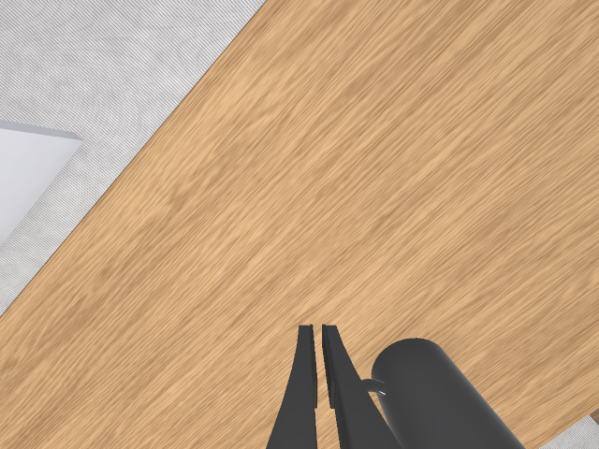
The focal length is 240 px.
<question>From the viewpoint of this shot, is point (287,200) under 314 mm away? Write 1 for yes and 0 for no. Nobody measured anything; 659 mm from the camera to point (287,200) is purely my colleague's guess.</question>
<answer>1</answer>
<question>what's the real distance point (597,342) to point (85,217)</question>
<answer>494 mm</answer>
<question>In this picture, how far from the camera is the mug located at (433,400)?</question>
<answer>175 mm</answer>
